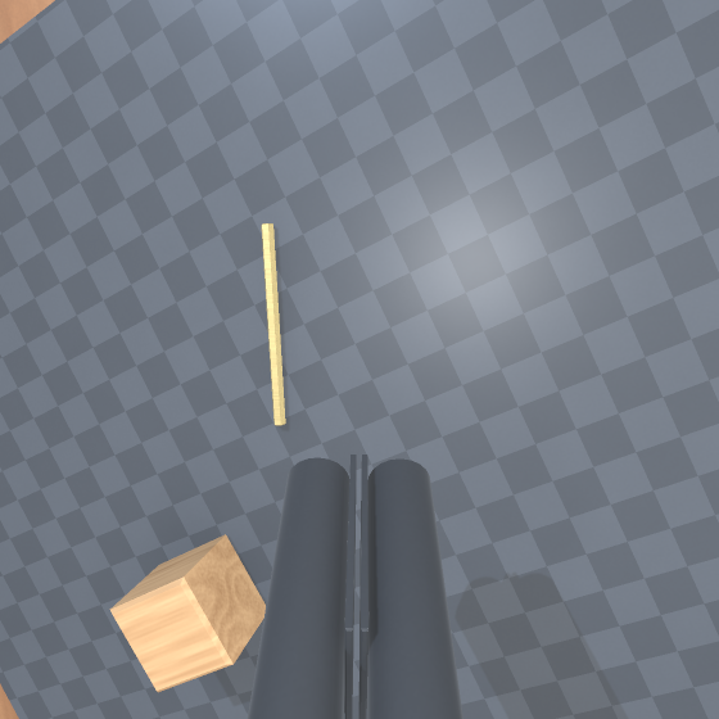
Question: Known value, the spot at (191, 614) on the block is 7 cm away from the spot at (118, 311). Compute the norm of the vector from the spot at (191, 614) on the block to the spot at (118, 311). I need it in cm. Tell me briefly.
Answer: 7 cm

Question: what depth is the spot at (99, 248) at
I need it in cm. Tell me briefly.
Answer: 14 cm from the camera.

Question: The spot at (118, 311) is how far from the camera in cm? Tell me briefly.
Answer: The camera is 14 cm from the spot at (118, 311).

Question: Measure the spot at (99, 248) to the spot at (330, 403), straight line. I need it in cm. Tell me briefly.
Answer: I get 7 cm.

